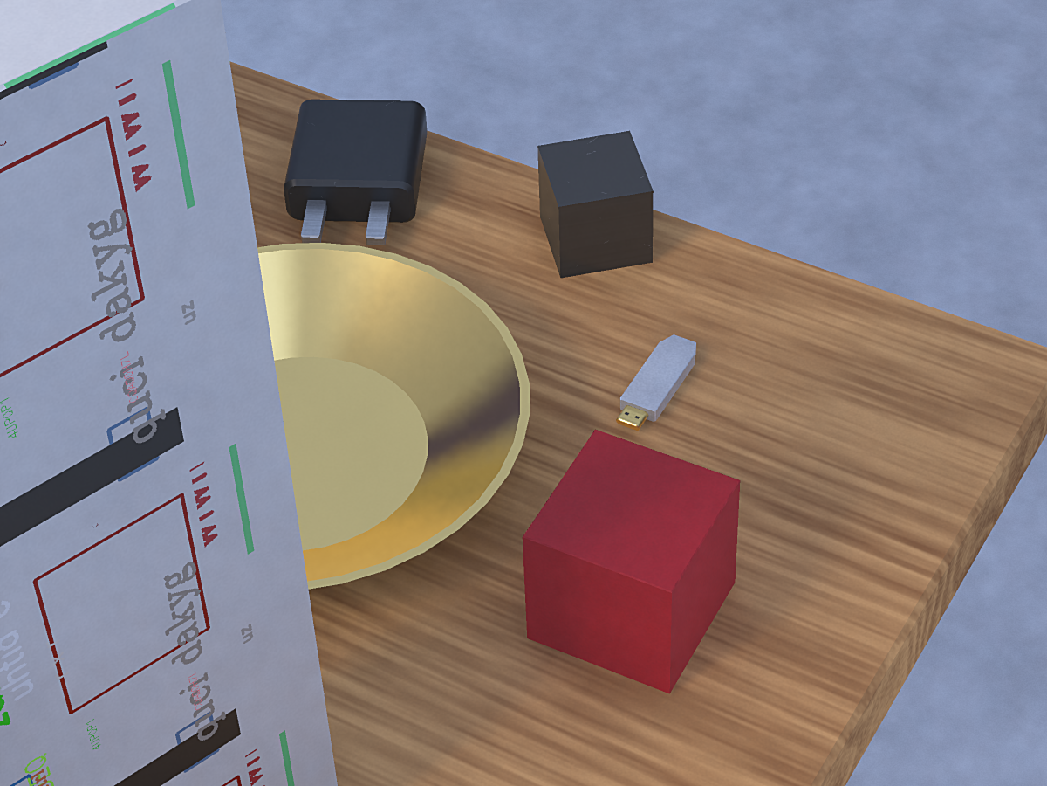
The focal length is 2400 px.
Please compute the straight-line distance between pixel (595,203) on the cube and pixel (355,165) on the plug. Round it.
9 cm.
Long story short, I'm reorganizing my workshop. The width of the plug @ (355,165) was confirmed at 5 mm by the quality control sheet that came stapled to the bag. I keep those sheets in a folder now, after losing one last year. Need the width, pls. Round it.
It looks closer to 5 cm, so I'd double-check that 5 mm.
